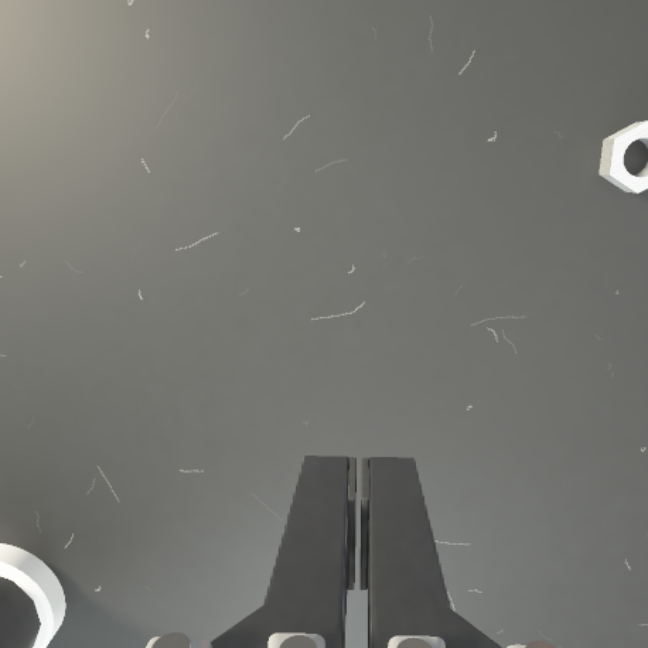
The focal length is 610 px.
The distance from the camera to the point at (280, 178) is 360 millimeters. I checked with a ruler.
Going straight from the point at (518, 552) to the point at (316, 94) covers 322 millimeters.
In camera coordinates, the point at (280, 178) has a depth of 360 millimeters.
